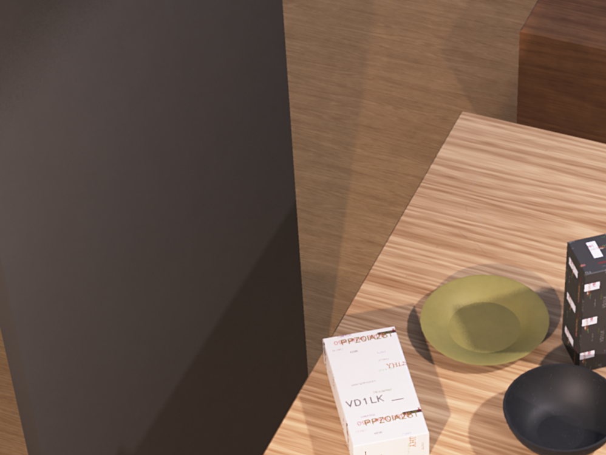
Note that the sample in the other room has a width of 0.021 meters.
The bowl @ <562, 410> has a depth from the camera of 2.2 meters.
